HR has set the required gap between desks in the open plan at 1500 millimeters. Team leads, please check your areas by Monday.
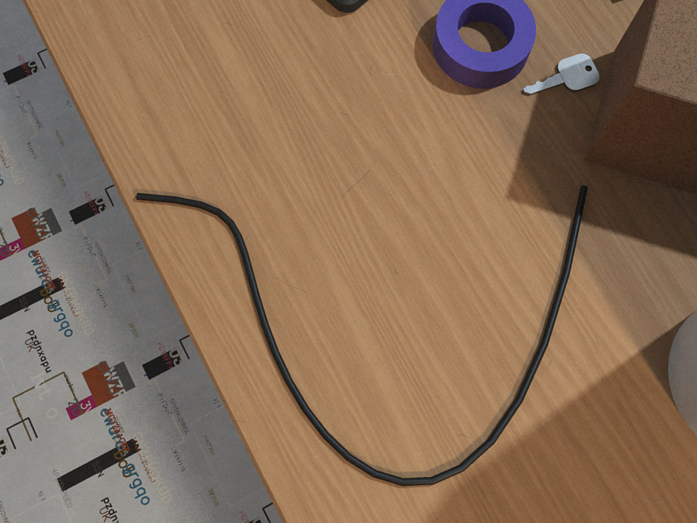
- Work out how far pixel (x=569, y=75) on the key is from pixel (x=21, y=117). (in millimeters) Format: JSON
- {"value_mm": 888}
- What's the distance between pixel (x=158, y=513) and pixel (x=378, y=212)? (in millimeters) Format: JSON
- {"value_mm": 681}
